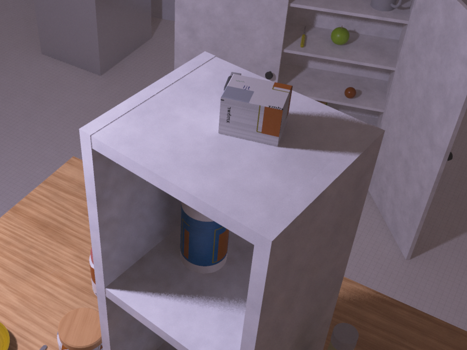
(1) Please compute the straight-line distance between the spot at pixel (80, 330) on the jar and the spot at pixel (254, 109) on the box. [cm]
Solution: ~51.4 cm.
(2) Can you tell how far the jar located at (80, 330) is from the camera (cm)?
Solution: ~100.3 cm.
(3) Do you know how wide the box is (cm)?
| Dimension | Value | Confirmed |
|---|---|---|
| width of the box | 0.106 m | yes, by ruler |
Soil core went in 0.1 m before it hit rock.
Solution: 10.6 cm.
